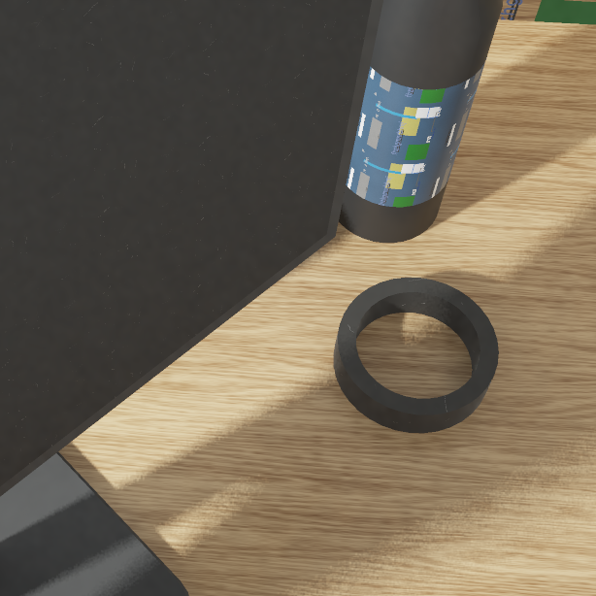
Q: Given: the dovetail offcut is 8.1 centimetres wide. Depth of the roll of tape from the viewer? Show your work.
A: Real span ≈ 9.7 cm
Endpoints: (339, 329), (492, 380)
Span in pixels = √((492 − 339)² + (380 − 329)²) = 161 px
Focal length ≈ 1300 px
Distance = focal length × real span / span in pixels = 1300 × 9.7 / 161 = 78.3 cm
